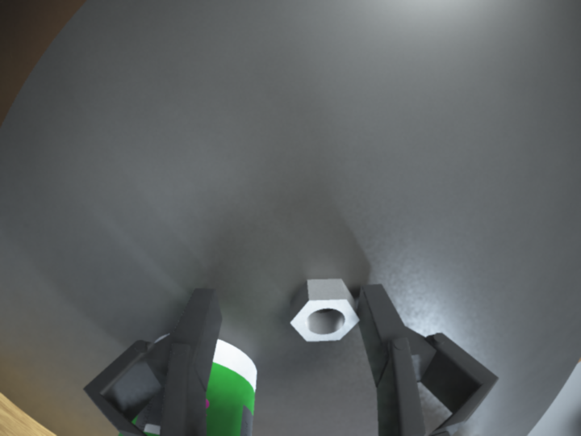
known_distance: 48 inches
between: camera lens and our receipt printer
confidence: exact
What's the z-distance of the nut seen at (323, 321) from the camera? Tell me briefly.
4.8 inches.
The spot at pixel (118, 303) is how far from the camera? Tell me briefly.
I'd estimate 5 inches.
